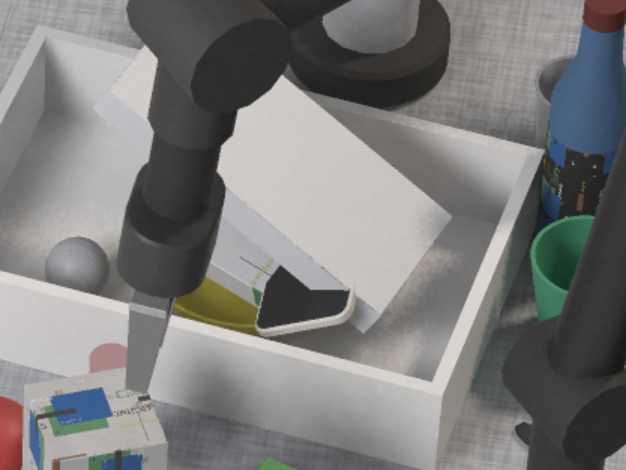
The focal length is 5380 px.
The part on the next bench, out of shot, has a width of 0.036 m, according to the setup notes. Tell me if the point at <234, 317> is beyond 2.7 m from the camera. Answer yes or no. Yes.
